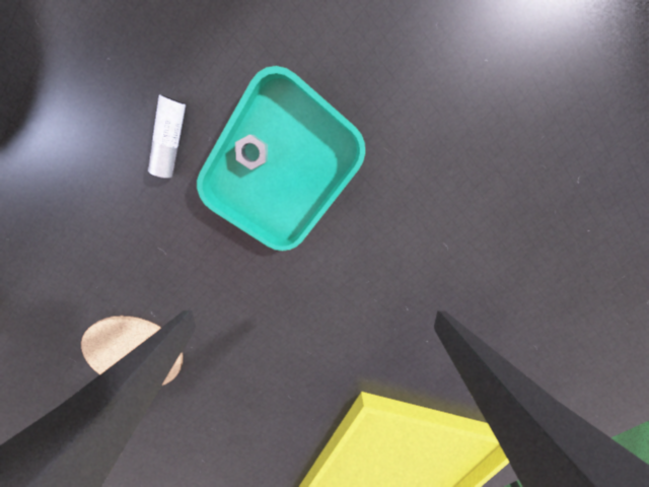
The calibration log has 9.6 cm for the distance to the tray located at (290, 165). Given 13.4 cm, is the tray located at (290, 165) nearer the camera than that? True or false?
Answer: True.
